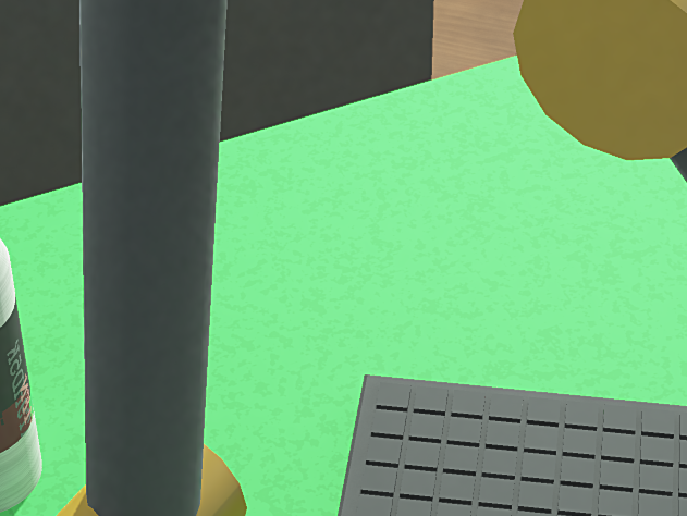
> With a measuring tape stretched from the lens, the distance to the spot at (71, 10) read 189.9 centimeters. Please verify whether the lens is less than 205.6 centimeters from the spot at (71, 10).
Yes.
